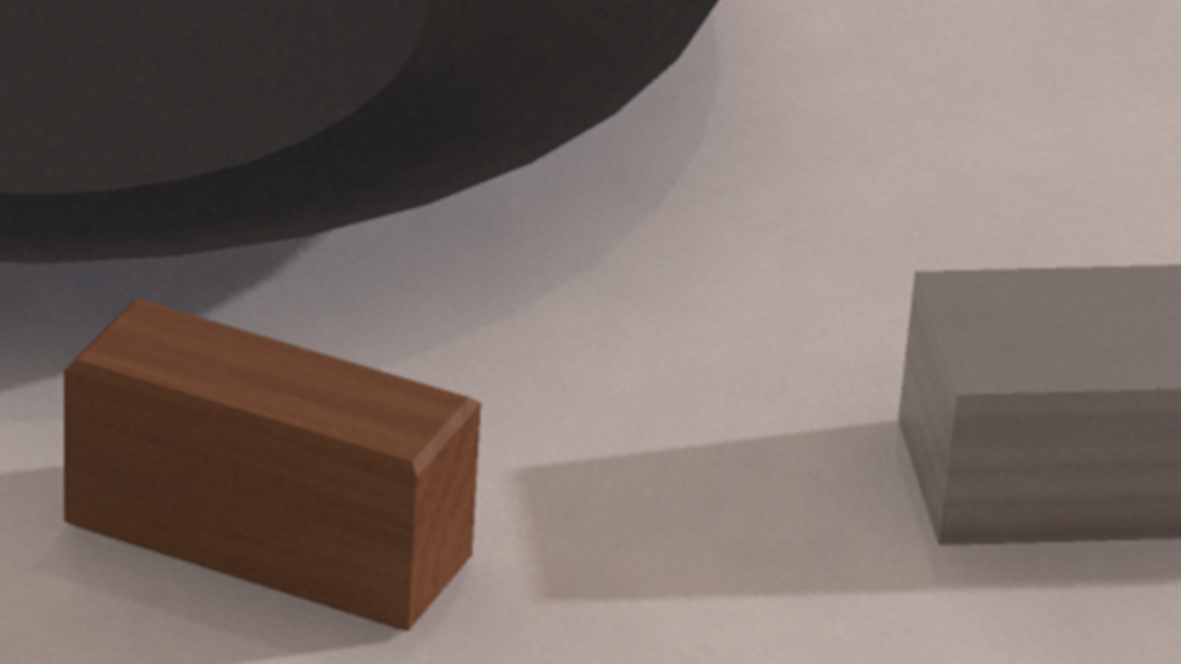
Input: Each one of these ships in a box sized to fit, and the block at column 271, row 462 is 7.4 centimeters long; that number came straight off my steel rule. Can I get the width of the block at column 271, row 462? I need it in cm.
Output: 4.1 centimeters
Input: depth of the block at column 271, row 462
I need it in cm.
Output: It's 90.2 centimeters away.
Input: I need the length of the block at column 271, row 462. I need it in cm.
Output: 7.4 centimeters end to end.
